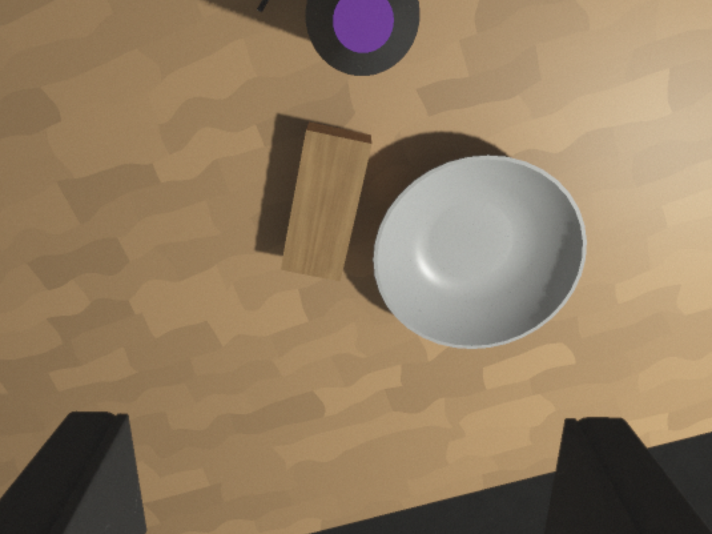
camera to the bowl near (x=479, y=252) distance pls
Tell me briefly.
The camera is 0.519 meters from the bowl near (x=479, y=252).
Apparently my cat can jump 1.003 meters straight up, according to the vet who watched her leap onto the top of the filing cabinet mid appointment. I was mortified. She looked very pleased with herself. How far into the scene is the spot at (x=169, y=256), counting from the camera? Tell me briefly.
Somewhere near 0.526 meters.
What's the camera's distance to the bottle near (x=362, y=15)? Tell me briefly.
Around 0.292 meters.
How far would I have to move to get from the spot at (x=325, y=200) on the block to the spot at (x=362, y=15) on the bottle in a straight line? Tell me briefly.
About 0.195 meters, straight-line.
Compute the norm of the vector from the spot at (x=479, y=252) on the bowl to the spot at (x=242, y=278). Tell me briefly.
My estimate is 0.21 meters.
